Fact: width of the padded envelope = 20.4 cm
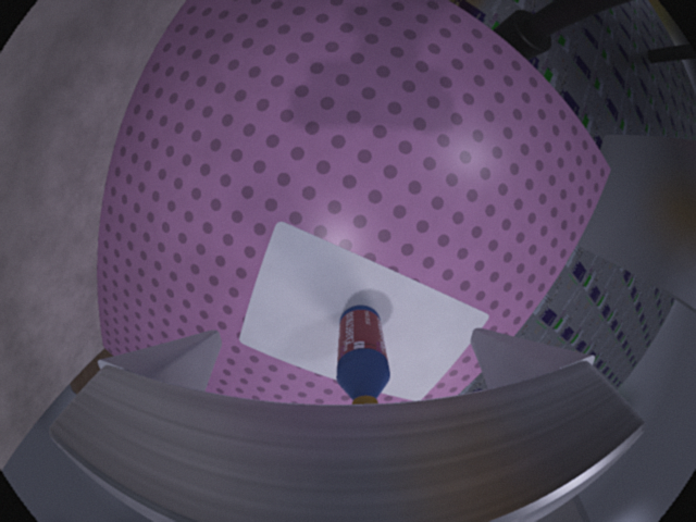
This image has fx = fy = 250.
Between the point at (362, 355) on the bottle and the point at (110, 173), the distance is 56.6 cm.
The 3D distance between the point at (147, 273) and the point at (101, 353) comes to 125.6 cm.
